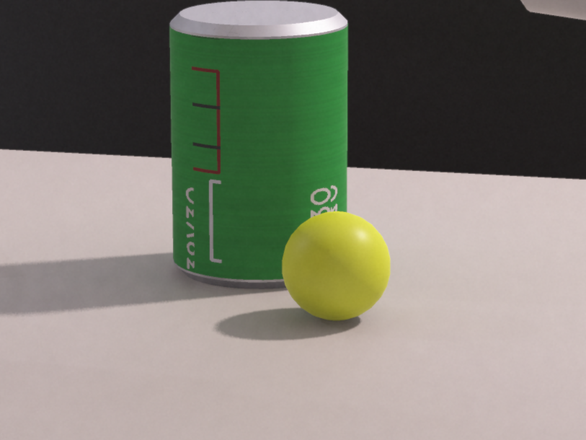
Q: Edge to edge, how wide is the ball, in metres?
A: About 0.042 metres
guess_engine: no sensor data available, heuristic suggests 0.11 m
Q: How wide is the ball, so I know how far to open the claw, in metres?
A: About 0.042 metres
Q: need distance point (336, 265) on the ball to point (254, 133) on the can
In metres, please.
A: About 0.079 metres
